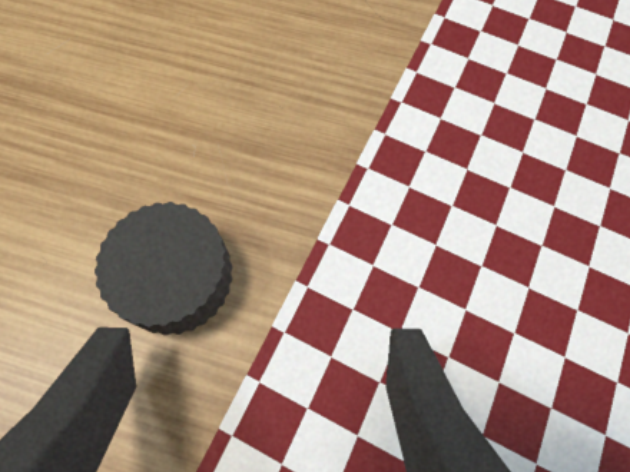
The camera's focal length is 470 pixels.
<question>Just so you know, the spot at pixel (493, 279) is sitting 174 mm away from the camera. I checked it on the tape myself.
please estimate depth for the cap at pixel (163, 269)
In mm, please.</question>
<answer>roughly 151 mm</answer>
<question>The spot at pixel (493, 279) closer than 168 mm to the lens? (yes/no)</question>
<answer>no</answer>
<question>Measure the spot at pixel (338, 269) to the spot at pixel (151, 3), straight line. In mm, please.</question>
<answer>roughly 154 mm</answer>
